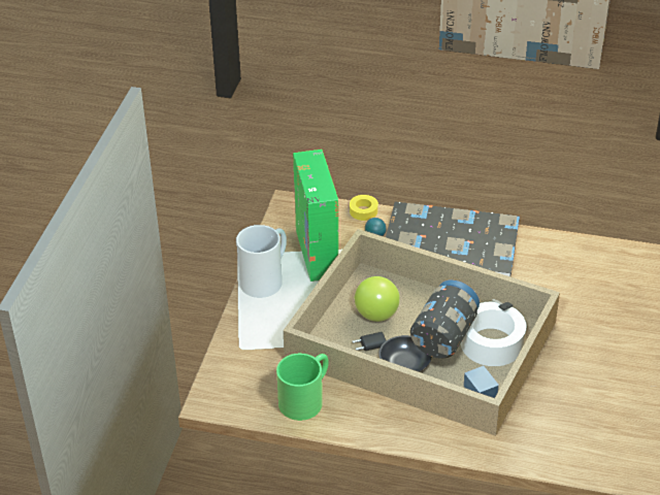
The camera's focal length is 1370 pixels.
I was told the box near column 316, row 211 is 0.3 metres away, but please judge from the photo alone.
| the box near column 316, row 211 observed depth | 2.46 metres |
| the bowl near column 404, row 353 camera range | 2.42 metres |
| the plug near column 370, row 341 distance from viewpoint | 2.42 metres |
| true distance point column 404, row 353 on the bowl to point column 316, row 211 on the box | 0.3 metres |
